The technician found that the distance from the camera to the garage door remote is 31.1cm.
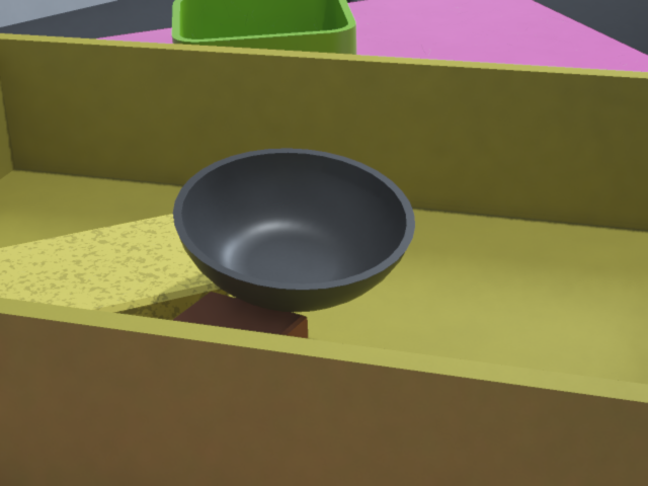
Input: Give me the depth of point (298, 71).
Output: roughly 57.7cm
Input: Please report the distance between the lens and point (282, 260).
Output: roughly 44.1cm
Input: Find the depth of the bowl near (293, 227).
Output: roughly 45.8cm
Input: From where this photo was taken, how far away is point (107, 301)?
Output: roughly 45.5cm
